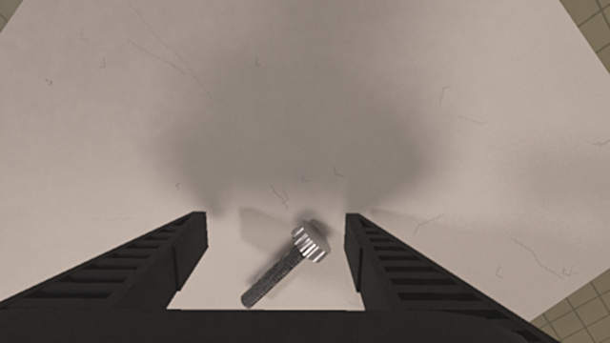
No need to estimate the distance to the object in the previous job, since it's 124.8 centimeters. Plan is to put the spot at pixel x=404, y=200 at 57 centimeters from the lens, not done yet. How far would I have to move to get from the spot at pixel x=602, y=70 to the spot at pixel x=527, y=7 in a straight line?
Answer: 4.4 centimeters
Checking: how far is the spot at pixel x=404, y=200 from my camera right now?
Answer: 13.8 centimeters
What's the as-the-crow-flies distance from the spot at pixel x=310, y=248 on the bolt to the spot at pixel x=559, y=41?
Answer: 13.5 centimeters
